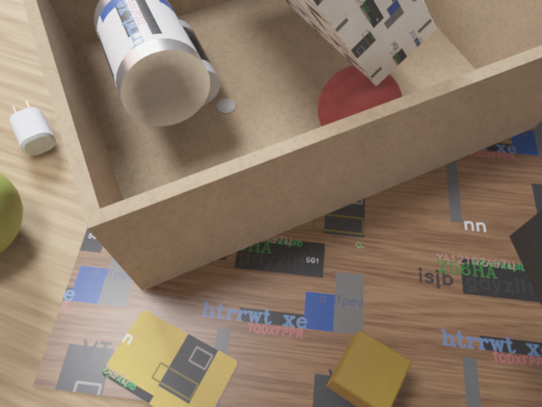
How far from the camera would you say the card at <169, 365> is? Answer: 32.2 cm
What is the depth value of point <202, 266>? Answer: 35.9 cm
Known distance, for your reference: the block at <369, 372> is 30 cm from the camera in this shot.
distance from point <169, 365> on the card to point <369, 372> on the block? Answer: 15.3 cm
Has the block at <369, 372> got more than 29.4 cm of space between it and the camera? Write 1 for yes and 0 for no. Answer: 1
